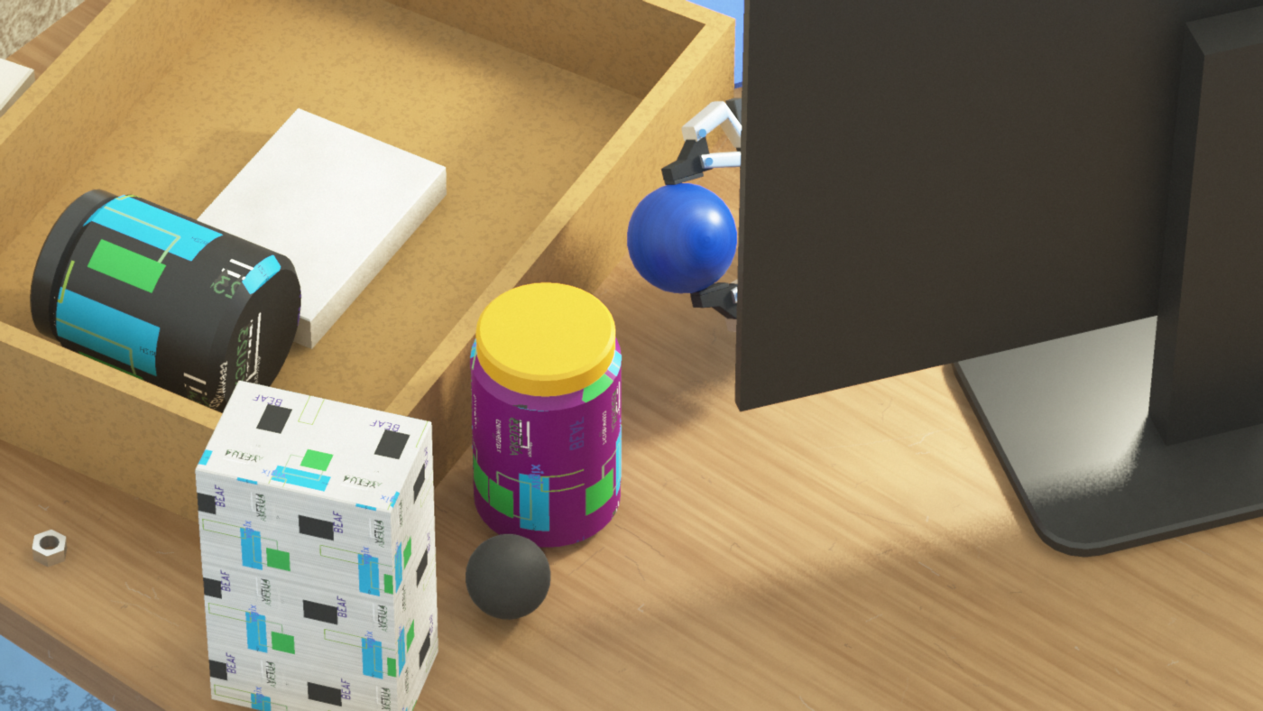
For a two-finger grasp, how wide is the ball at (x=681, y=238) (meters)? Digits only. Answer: 0.06
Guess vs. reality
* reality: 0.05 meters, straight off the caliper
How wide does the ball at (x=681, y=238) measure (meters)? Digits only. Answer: 0.05
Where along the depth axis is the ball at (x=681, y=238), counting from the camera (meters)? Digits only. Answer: 2.63
